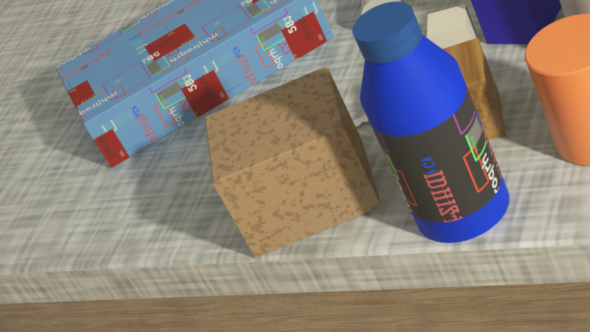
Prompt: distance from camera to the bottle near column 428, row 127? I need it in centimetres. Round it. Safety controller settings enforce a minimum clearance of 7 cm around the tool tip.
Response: 62

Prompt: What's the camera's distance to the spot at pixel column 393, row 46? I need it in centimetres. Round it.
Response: 60

